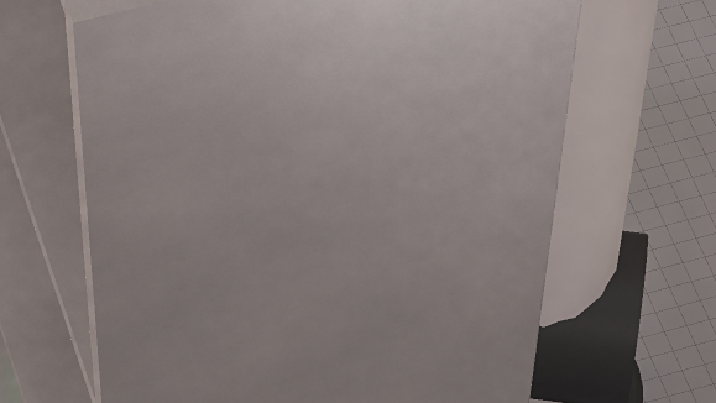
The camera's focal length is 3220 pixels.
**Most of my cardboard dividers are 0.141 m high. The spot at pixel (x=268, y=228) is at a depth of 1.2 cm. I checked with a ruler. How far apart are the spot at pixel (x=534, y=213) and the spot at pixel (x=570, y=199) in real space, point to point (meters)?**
0.427 m

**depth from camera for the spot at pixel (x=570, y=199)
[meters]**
1.652 m

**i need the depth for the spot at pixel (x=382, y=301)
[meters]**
1.243 m

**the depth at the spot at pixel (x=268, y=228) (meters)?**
I think there's been a mix-up: it looks like 1.177 m, not 1.2 cm.

